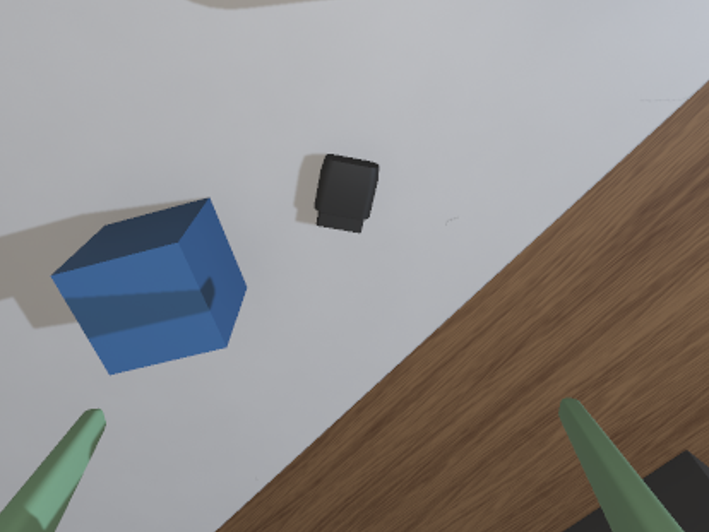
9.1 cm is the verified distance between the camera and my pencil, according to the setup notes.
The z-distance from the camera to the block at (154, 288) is 18.2 cm.
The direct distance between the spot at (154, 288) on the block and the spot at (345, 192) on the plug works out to 8.1 cm.
